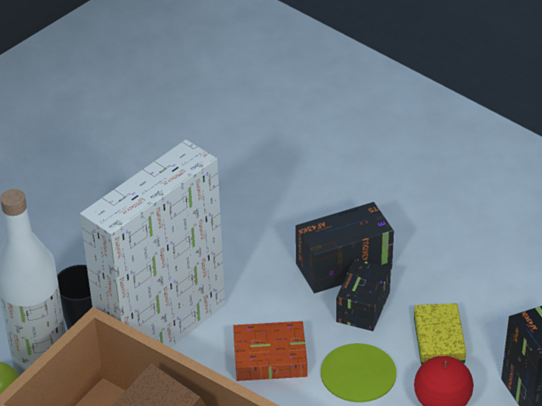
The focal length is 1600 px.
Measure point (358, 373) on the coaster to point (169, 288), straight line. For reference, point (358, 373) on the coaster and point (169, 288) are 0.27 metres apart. 0.27 metres.
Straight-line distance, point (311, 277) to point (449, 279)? 0.19 metres.
